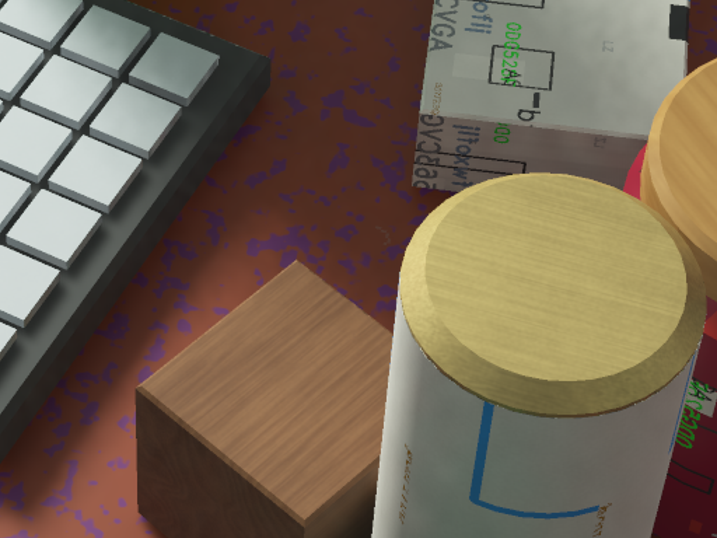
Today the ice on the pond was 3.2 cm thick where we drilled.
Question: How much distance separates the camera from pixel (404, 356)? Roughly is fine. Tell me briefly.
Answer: Somewhere near 46 cm.

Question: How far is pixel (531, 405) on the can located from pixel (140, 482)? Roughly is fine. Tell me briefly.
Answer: Close to 15 cm.

